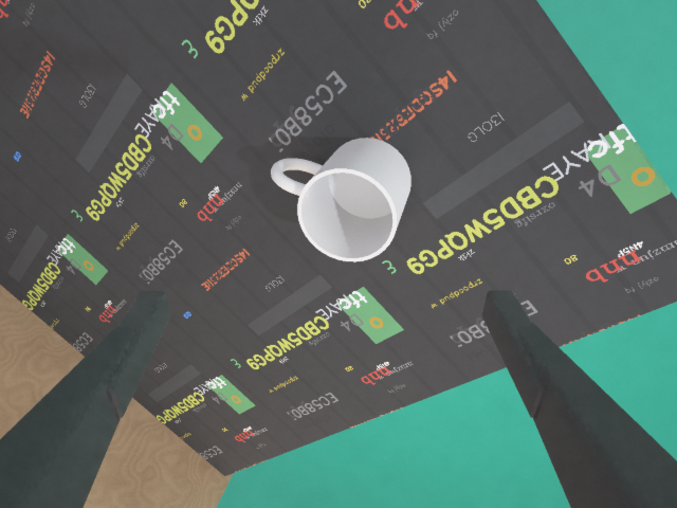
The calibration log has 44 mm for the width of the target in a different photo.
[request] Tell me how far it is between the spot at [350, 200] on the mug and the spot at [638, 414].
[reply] ~1498 mm.
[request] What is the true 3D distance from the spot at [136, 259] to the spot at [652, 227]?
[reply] ~531 mm.
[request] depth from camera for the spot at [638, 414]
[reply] ~1429 mm.
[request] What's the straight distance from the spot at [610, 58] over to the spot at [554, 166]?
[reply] ~835 mm.
